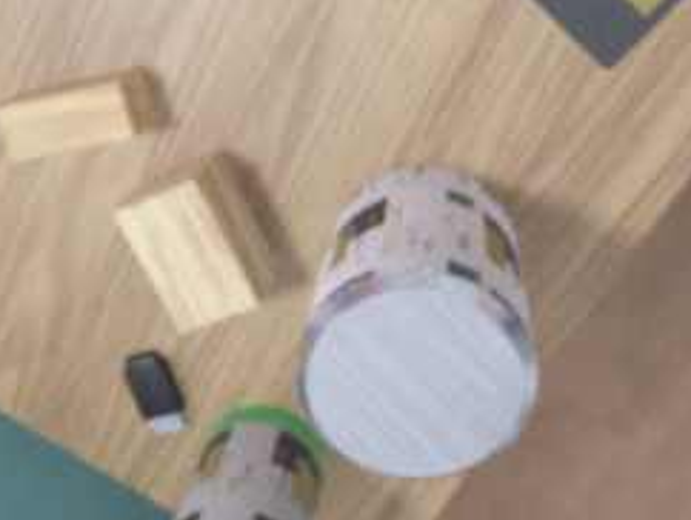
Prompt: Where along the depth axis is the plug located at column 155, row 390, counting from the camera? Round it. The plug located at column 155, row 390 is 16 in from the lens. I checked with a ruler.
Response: 16 in.

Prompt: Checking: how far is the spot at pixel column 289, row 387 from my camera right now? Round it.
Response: 16 in.

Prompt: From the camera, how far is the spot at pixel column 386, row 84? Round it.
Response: 14 in.

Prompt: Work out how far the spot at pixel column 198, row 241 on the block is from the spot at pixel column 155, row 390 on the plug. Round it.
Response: 4 in.

